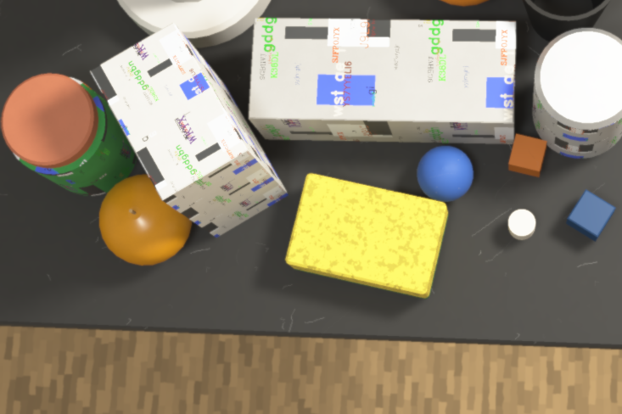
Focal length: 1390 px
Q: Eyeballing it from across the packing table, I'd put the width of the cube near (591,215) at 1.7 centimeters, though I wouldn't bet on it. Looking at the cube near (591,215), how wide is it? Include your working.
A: Distance ~ 104.3 cm
Endpoints: (575, 206), (605, 224)
Size in pixels = sqrt((605 - 575)**2 + (224 - 206)**2) = 35 px
True size = distance * size in pixels / focal length = 104.3 * 35 / 1390 = 2.6 cm
